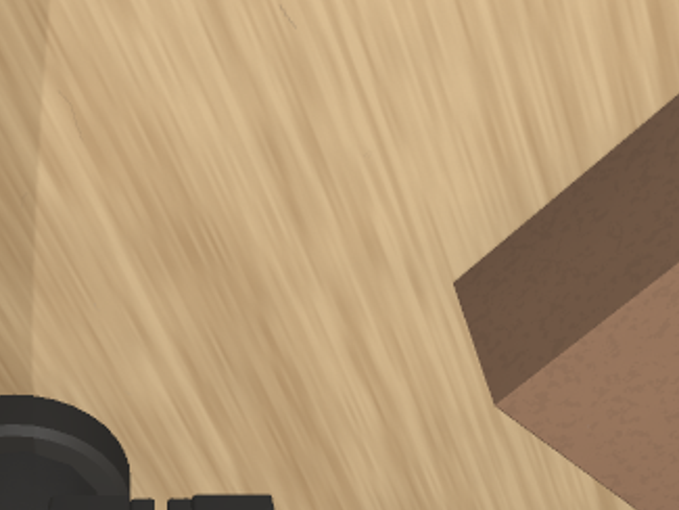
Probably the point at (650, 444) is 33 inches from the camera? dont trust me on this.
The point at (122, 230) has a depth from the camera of 19 inches.
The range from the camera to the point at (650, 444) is 18 inches.
